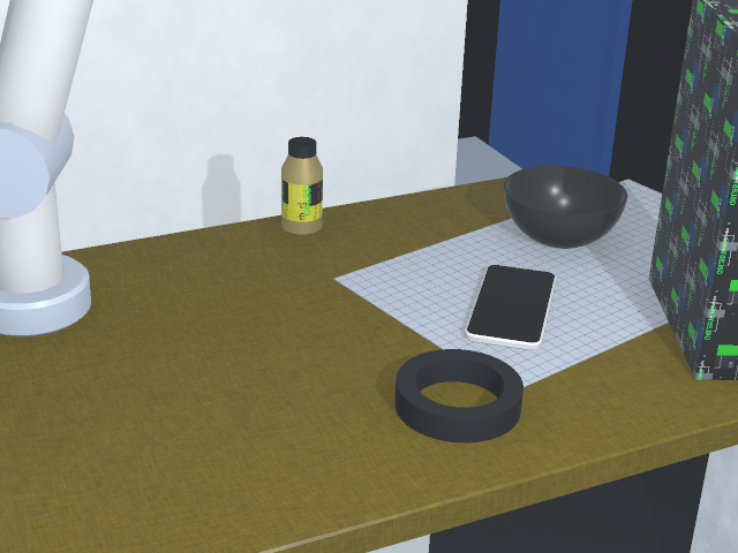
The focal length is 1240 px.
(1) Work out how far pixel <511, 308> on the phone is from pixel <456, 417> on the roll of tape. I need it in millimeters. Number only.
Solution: 223
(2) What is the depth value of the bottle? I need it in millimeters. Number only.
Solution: 1320
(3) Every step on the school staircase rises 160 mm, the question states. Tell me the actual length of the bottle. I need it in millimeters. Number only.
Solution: 104
